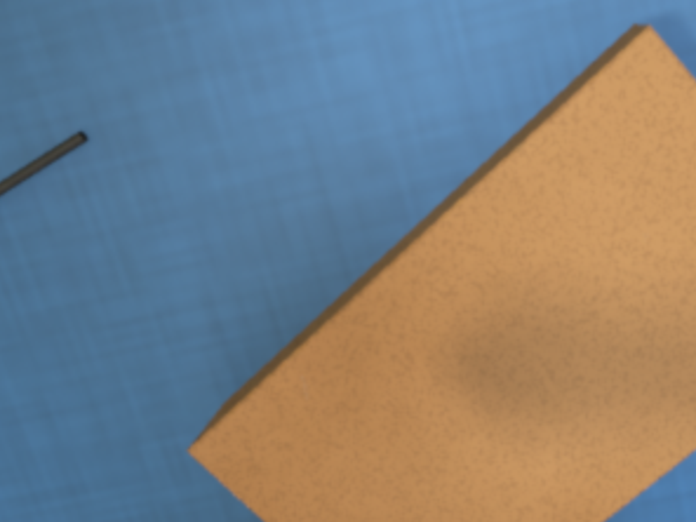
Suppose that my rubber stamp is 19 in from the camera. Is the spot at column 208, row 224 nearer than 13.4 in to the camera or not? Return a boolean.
True
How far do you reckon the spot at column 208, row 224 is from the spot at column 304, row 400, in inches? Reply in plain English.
2.4 in or so.
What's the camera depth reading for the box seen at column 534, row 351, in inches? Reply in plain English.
Roughly 9.4 in.
